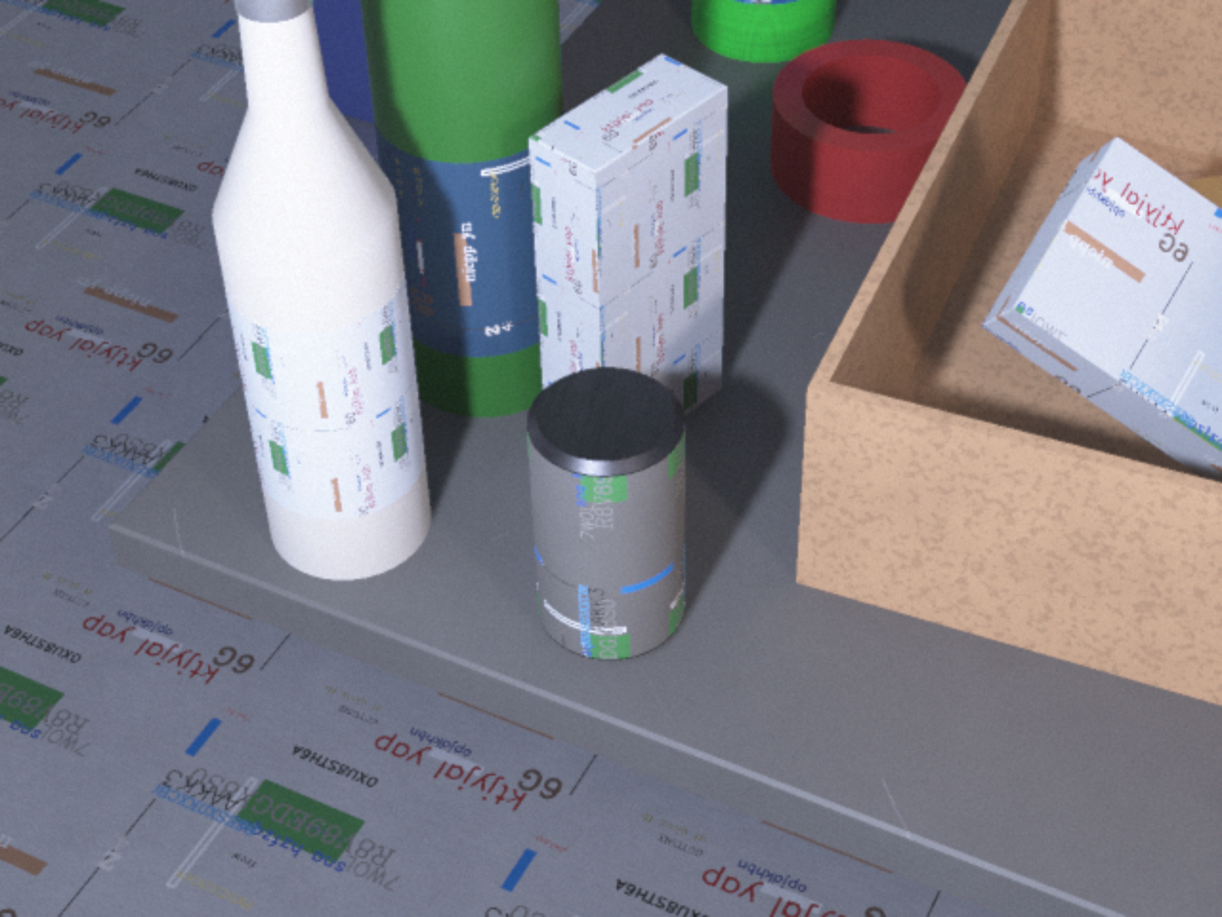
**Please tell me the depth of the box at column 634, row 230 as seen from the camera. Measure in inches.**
37.8 inches

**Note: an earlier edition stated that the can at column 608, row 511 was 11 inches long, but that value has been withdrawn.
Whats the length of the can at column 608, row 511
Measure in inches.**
5.2 inches

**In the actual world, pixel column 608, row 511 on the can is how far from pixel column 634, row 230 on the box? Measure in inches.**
5.6 inches

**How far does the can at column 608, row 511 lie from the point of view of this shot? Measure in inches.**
35 inches

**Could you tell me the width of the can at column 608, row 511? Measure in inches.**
2.5 inches

